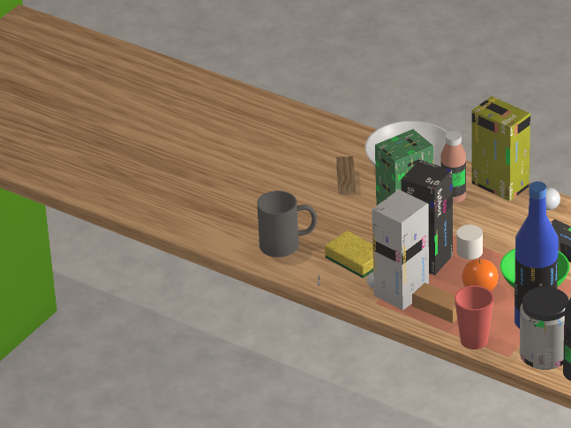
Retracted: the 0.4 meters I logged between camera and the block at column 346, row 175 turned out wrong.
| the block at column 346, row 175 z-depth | 5.4 meters |
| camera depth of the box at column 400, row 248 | 5.1 meters |
